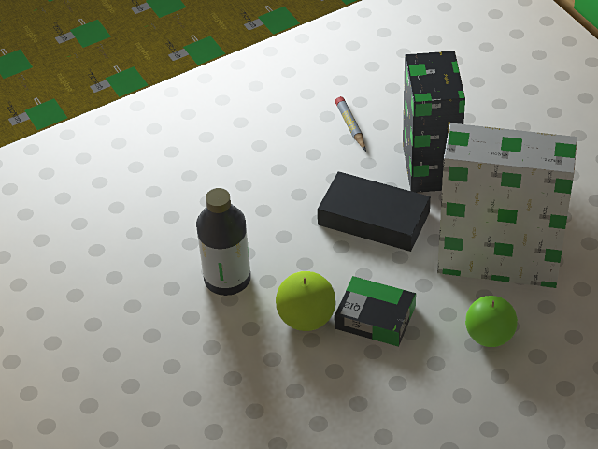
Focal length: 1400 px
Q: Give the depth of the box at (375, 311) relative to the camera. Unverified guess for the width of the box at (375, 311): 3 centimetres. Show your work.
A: Real span ≈ 8.8 cm
Endpoints: (341, 301), (409, 320)
Span in pixels = √((409 − 341)² + (320 − 301)²) = 71 px
Distance from the camera = focal length × real span ÷ span in pixels = 1400 × 8.8 ÷ 71 = 173.5 cm
